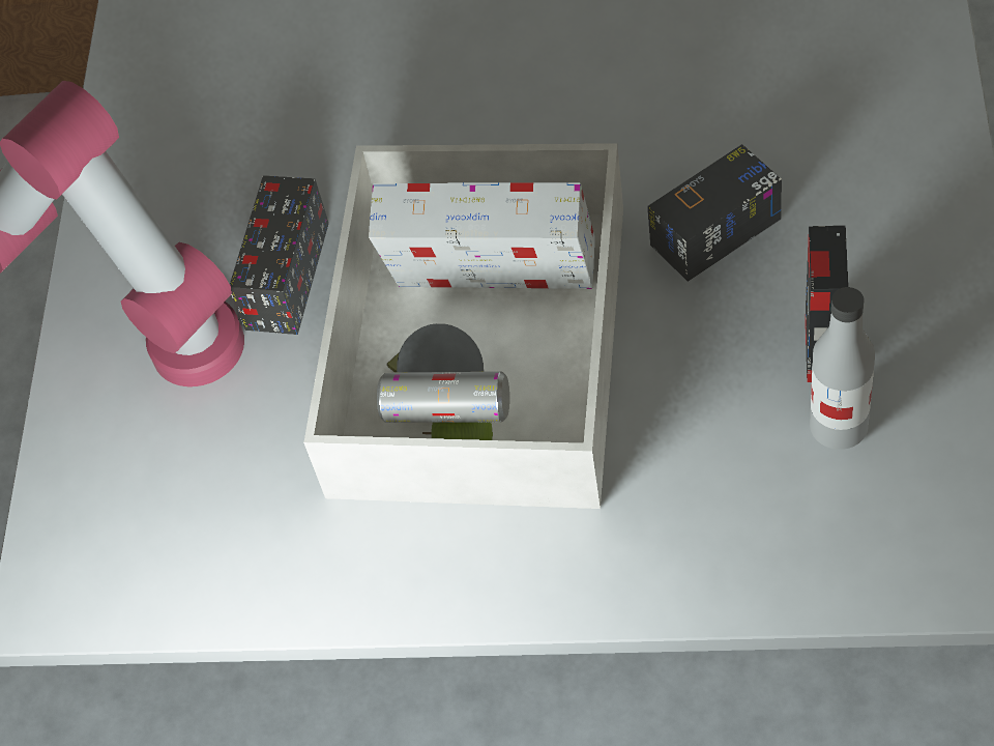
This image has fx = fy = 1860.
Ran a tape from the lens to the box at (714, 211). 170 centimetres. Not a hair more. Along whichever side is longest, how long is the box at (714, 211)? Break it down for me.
Distance = 170.0 cm (your figure)
Endpoints: (657, 250), (774, 172)
Span in pixels = √((774 - 657)² + (250 - 172)²) = 141 px
Physical span = distance · span in pixels / focal length = 170.0 · 141 / 1860 = 12.9 cm
